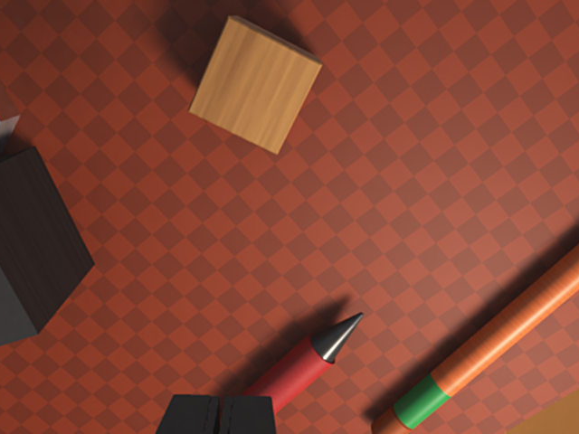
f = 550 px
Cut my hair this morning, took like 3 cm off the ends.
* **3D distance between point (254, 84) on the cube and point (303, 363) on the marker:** 10 cm
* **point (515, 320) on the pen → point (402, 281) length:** 4 cm
